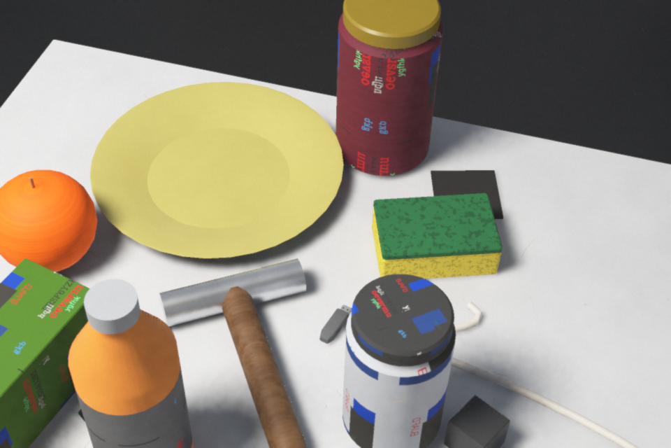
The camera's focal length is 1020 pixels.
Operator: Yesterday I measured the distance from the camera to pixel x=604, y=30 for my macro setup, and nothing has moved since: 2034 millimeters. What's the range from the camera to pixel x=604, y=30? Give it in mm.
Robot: 2034 millimeters, as you mentioned.
